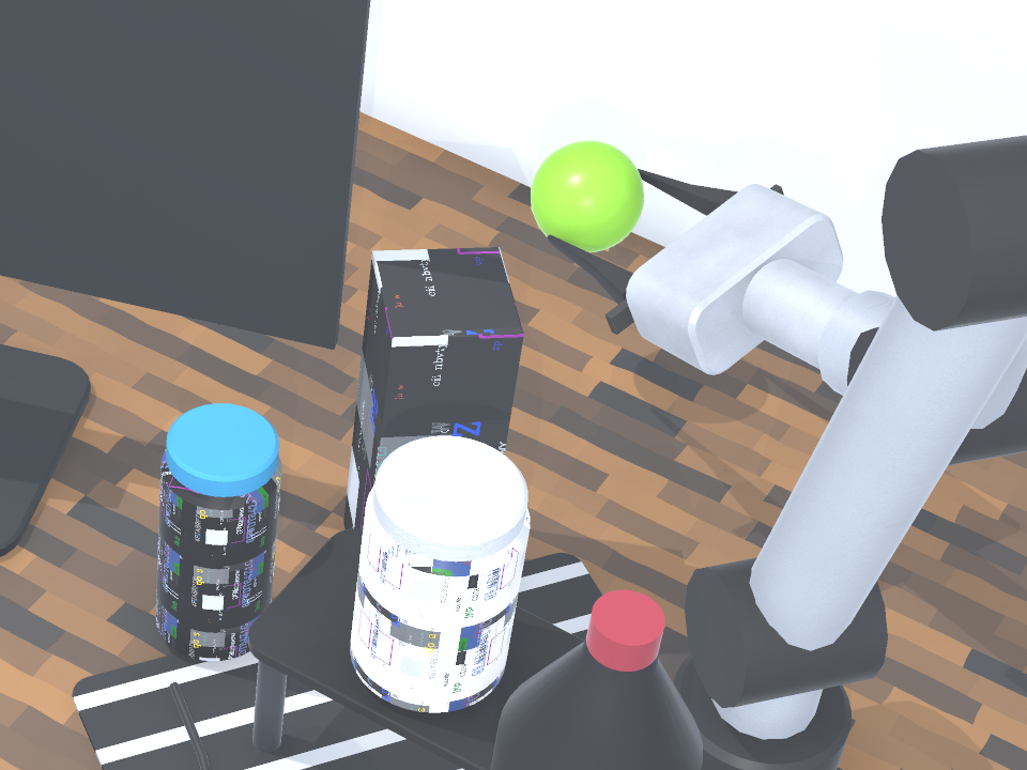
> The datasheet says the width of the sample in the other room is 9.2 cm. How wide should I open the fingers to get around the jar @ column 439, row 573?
7.8 cm
